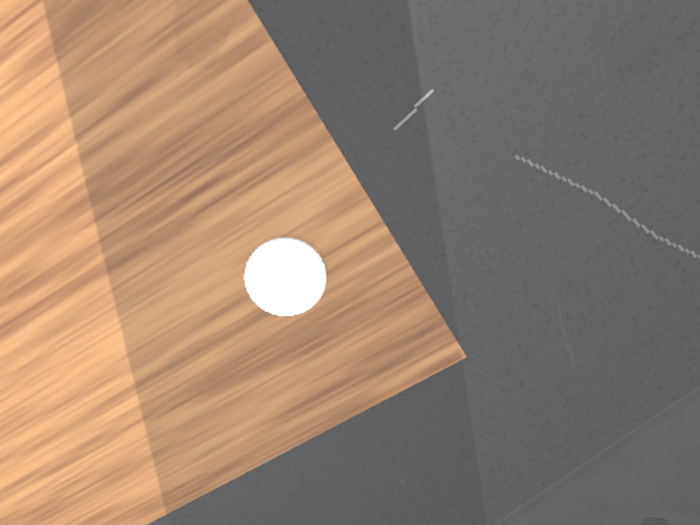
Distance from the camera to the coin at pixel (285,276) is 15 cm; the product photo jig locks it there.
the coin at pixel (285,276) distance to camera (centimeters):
15
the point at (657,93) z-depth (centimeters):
14
